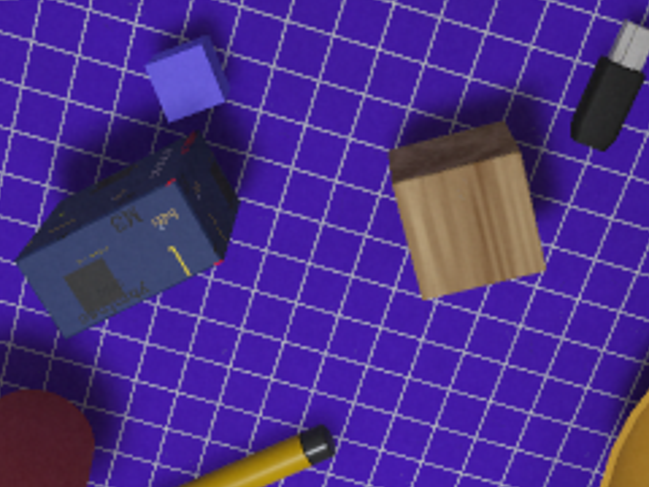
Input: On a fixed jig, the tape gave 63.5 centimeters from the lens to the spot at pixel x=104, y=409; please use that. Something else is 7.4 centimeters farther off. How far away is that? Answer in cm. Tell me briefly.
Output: That comes to 70.9 centimeters.
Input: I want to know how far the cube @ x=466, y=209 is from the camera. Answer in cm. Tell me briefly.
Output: The depth at the cube @ x=466, y=209 is 52.9 centimeters.
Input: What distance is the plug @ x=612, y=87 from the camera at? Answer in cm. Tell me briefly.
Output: The plug @ x=612, y=87 sits 55.2 centimeters from the camera.
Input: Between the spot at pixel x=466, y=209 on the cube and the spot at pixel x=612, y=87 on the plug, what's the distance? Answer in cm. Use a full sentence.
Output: In the real scene, the spot at pixel x=466, y=209 on the cube and the spot at pixel x=612, y=87 on the plug are separated by 9.6 centimeters, point to point.
